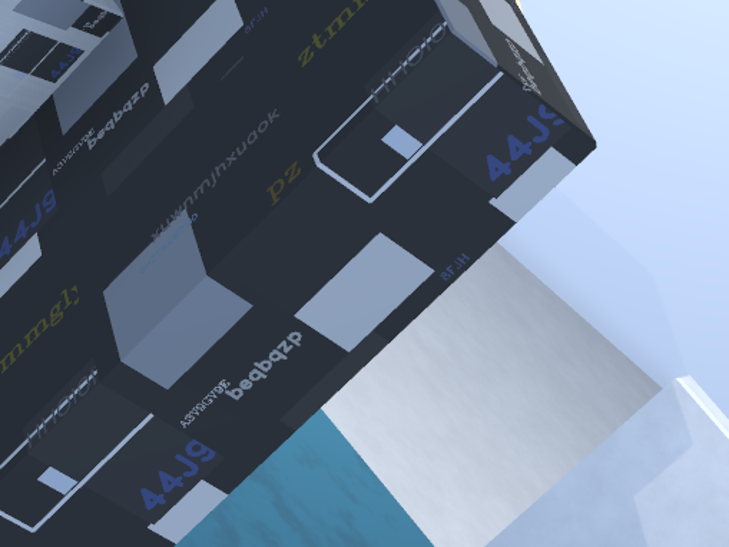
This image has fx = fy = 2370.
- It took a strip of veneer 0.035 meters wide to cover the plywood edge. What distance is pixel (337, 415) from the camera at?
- 2.962 meters
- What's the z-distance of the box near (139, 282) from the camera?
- 0.609 meters
